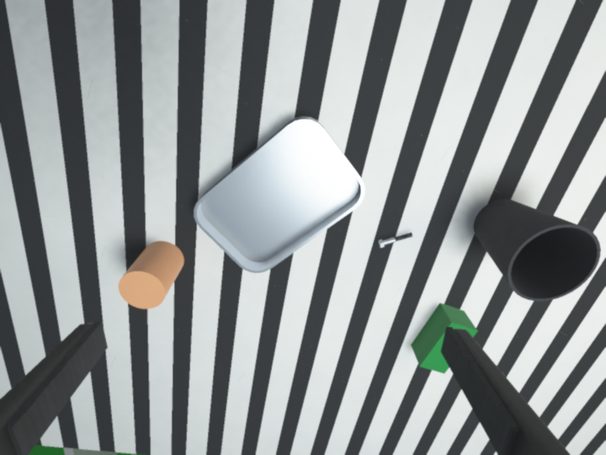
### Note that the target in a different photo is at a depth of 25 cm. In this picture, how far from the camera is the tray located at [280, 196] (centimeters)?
About 39cm.

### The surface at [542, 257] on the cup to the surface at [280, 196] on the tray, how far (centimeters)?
About 29.6cm.

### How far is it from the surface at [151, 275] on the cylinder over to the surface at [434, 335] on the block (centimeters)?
About 35.6cm.

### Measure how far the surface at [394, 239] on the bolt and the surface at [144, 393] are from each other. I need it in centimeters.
About 44.5cm.

